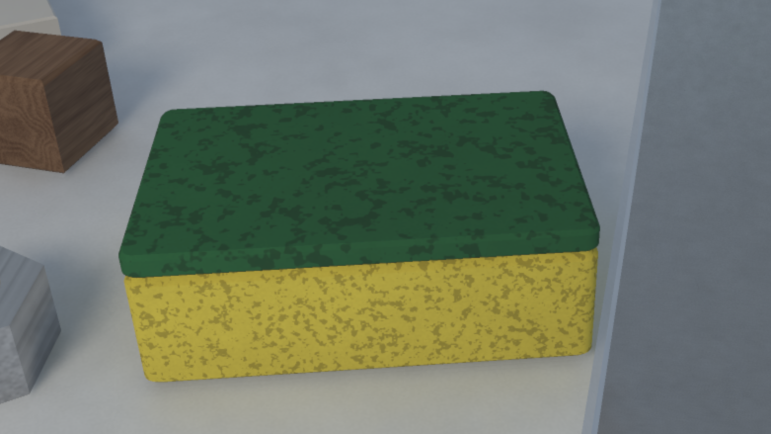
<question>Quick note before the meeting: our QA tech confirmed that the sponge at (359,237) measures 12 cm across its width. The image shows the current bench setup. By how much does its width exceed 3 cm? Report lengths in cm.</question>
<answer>9</answer>
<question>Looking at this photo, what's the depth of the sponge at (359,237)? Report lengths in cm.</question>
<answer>27.1</answer>
